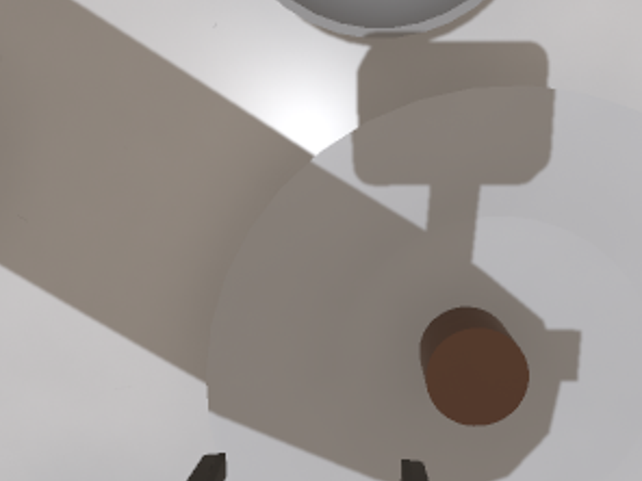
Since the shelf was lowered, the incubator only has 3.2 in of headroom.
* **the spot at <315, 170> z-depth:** 9 in
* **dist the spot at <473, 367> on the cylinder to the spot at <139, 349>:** 5 in
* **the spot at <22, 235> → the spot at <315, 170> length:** 5 in
